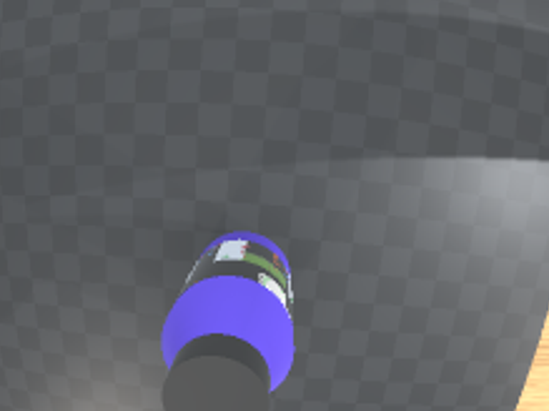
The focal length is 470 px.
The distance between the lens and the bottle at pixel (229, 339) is 124 millimeters.
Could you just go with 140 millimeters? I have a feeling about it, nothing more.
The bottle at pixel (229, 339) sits 124 millimeters from the camera.
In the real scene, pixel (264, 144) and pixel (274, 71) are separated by 33 millimeters, point to point.
